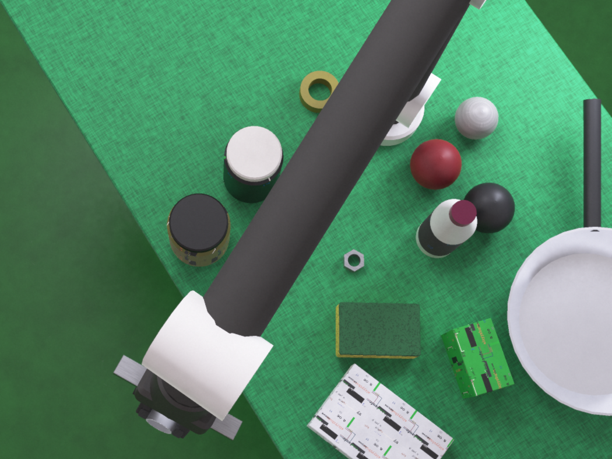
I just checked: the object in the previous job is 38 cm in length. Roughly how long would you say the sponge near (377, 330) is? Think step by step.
Depth ≈ 129.9 cm
Edges: (336, 329), (420, 331)
Apparent size = √((420 - 336)² + (331 - 329)²) = 84 px
Focal length ≈ 1020 px
Physical size = depth × apparent size / focal length = 129.9 × 84 / 1020 = 10.7 cm
